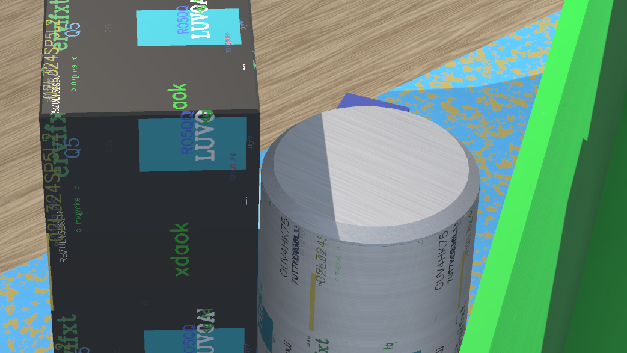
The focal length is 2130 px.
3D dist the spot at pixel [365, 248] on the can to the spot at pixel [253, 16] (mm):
1494
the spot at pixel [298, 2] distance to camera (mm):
2194
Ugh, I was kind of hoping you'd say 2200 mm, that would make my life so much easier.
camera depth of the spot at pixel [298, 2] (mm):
2194
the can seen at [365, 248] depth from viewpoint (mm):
690
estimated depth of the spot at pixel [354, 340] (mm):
715
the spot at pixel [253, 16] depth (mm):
2171
